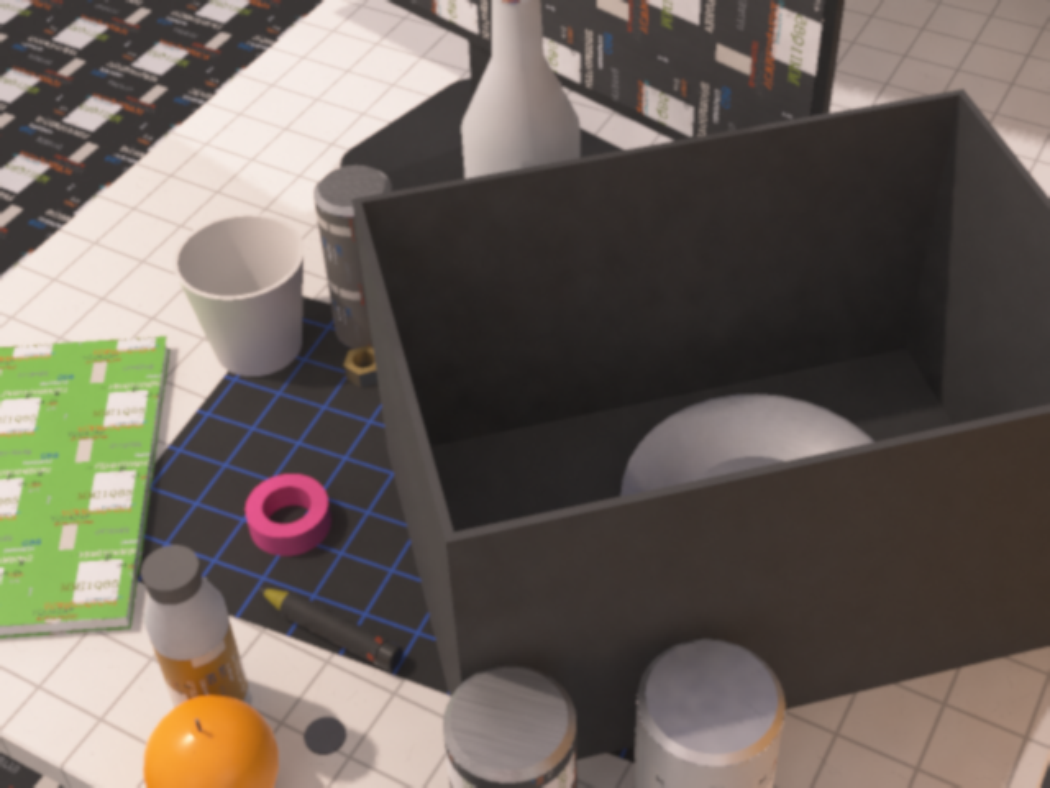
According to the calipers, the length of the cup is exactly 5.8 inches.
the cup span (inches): 5.8
